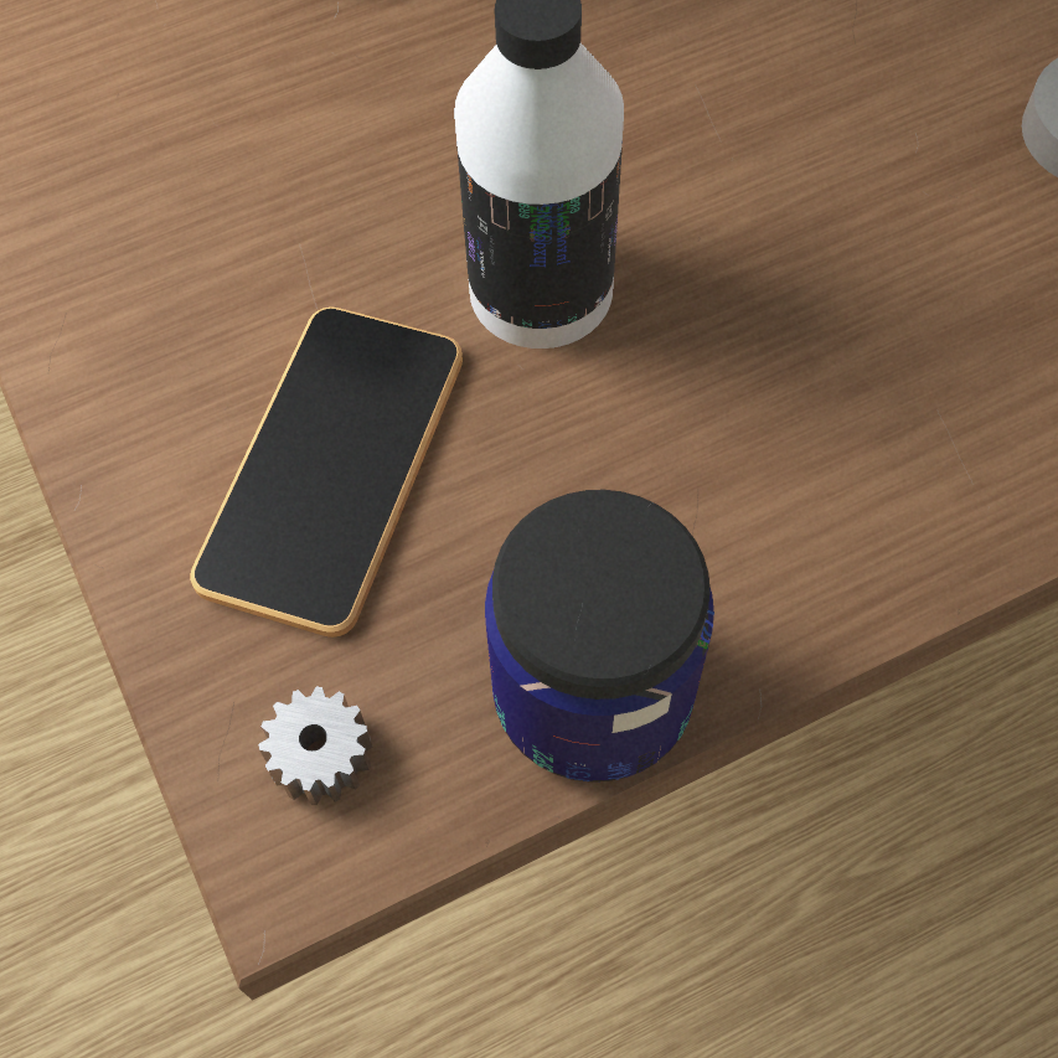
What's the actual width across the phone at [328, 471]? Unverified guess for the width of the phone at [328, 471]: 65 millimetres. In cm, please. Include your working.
Depth ≈ 59.0 cm
Opposite edges: (253, 438), (406, 500)
Span in pixels = √((406 - 253)² + (500 - 438)²) = 165 px
Focal length ≈ 1440 px
Physical span = depth · span in pixels / focal length = 59.0 · 165 / 1440 = 6.8 cm
